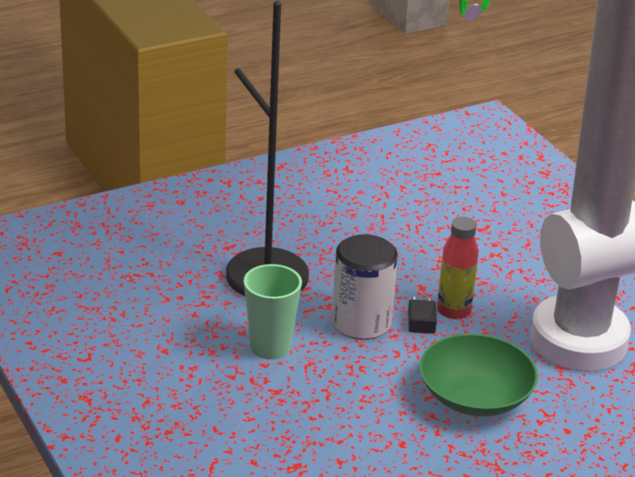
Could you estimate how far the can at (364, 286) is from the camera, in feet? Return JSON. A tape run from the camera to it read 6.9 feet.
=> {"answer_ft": 6.9}
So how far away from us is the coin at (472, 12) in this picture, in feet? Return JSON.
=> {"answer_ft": 7.4}
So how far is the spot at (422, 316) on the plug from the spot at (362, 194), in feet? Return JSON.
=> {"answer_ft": 1.1}
